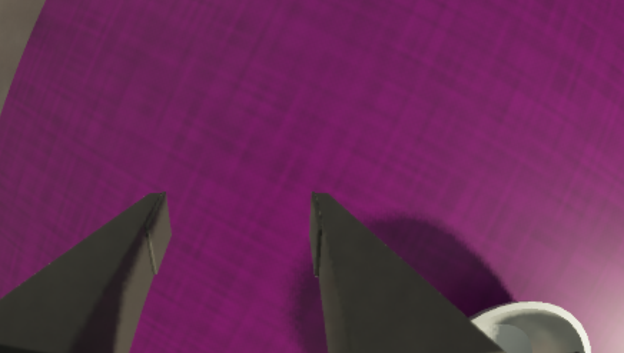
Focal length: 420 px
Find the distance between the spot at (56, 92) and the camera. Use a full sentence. Along the camera's viewing axis, the spot at (56, 92) is 0.198 m out.
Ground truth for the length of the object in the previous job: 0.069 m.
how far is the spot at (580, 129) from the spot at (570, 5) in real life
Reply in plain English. Straight-line distance, the spot at (570, 5) to the spot at (580, 129): 0.062 m.
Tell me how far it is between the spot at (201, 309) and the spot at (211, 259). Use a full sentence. The distance from the spot at (201, 309) to the spot at (211, 259) is 0.028 m.
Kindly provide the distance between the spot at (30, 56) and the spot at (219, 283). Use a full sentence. The straight-line distance between the spot at (30, 56) and the spot at (219, 283) is 0.169 m.
